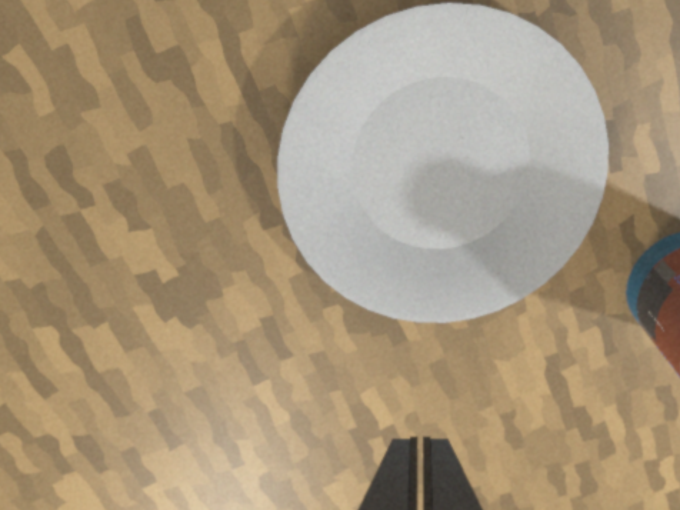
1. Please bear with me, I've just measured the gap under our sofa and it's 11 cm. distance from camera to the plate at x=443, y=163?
about 35.1 cm
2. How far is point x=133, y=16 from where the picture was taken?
about 32.4 cm
